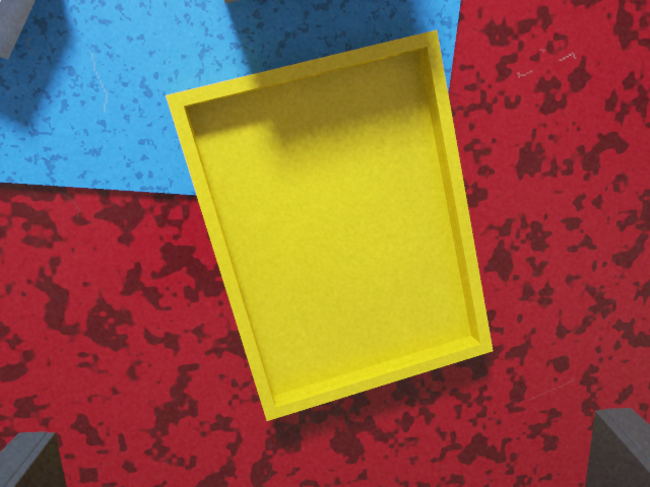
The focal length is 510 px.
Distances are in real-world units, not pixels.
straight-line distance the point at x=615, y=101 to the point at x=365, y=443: 6.5 inches.
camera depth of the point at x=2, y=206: 6.6 inches.
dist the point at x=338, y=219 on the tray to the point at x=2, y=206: 4.4 inches.
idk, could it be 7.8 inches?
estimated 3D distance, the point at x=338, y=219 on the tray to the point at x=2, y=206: 4.4 inches.
